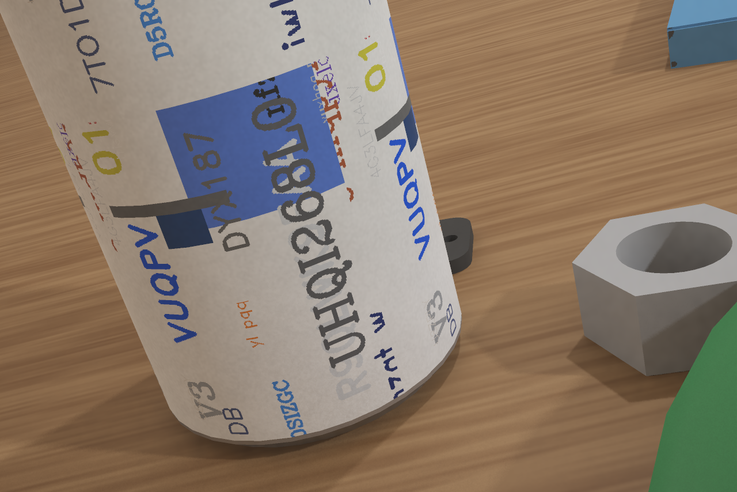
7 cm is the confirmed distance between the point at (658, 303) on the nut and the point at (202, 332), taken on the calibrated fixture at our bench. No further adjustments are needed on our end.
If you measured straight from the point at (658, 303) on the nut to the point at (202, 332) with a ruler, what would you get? 7 cm
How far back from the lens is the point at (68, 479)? 14.6 cm
